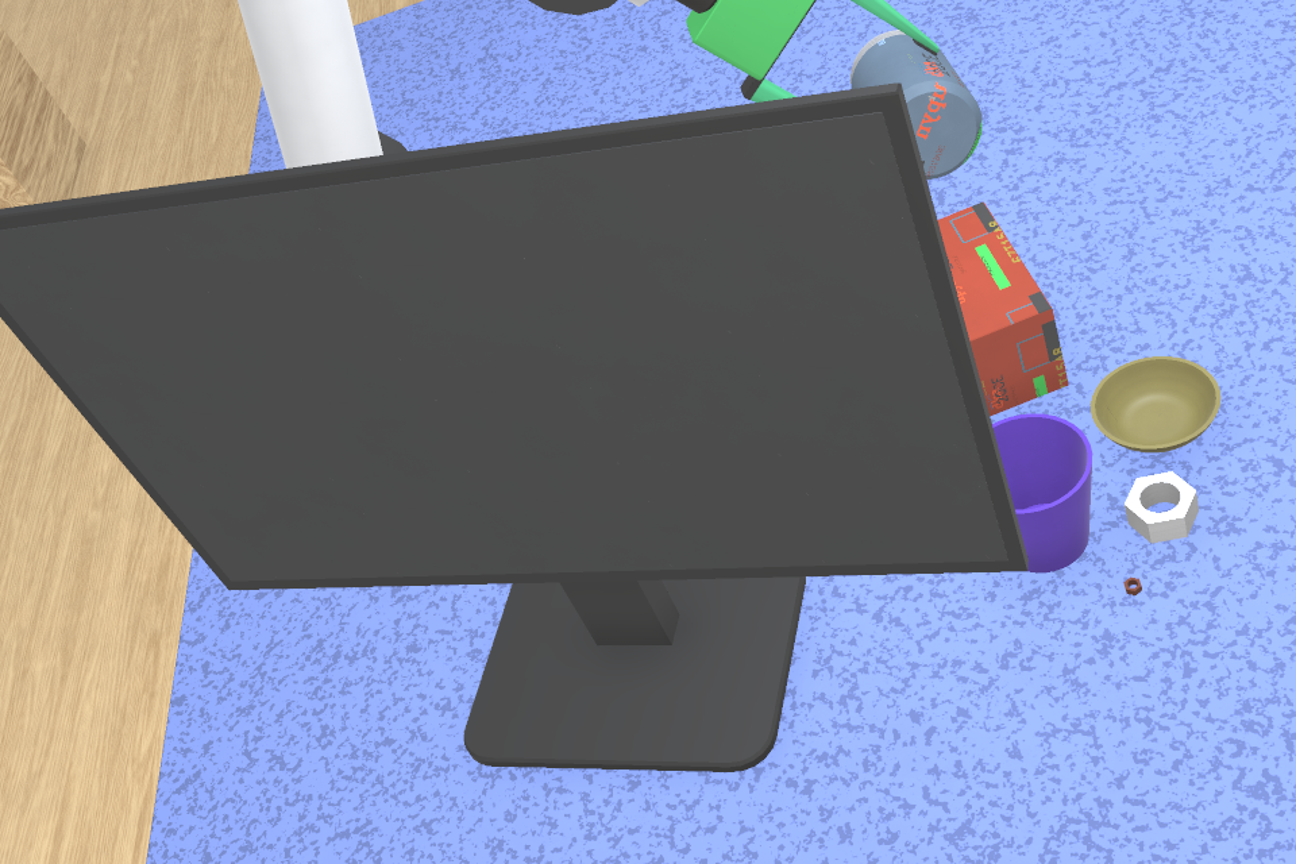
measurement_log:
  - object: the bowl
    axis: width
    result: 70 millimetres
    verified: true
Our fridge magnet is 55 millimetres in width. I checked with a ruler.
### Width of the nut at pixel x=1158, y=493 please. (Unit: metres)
0.037

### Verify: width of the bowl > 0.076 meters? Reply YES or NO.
NO

